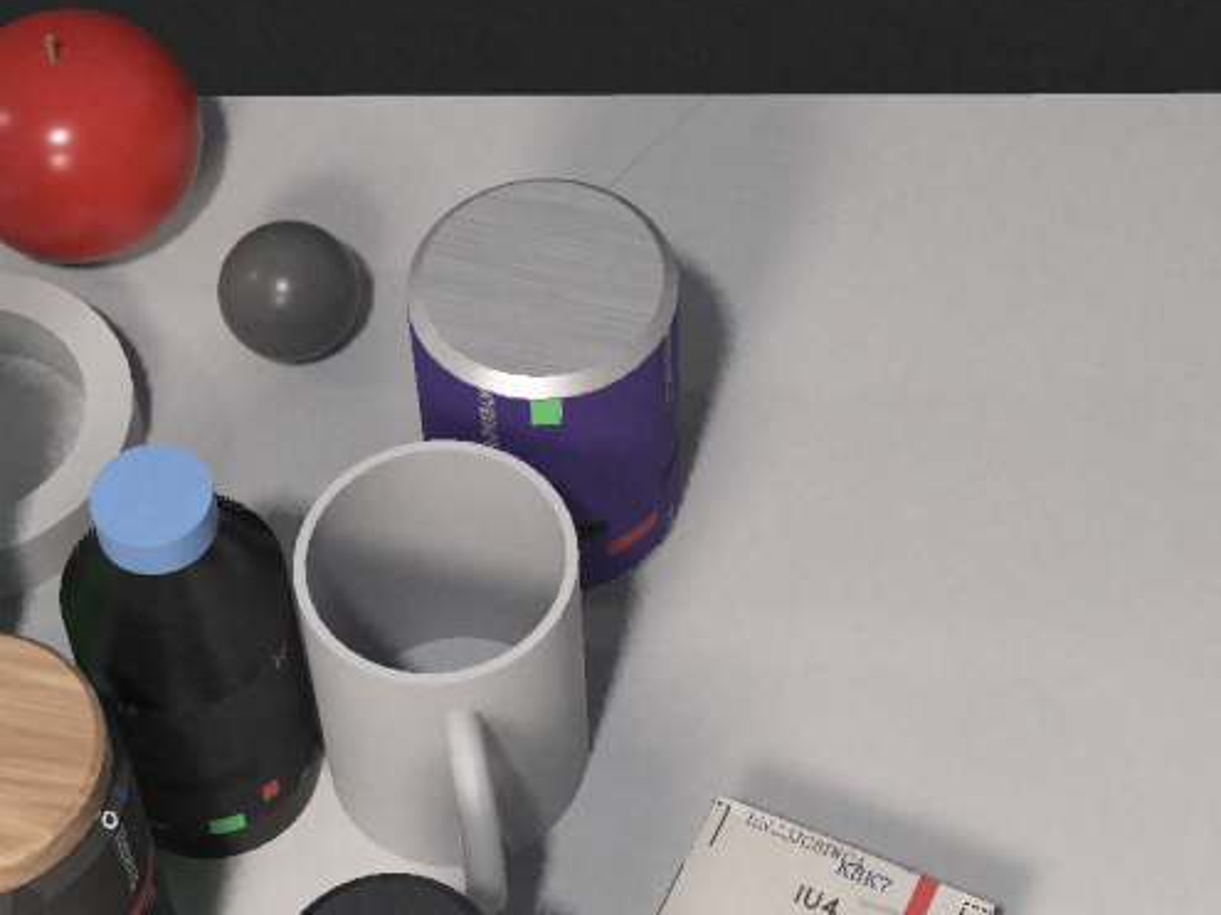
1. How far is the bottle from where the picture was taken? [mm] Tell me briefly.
Roughly 815 millimeters from the viewpoint.
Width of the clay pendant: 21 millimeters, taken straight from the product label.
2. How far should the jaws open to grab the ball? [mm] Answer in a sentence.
My estimate is 42 millimeters.
